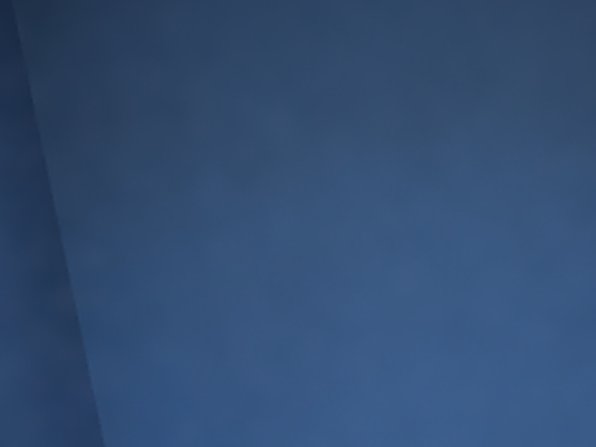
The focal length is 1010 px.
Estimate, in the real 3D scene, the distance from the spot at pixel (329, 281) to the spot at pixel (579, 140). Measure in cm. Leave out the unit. 5.9
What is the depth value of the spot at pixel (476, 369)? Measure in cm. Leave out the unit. 20.7
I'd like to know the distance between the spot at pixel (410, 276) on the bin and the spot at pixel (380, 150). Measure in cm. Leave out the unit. 2.7
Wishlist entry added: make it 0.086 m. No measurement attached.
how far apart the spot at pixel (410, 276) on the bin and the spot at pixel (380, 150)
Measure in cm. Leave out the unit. 2.7
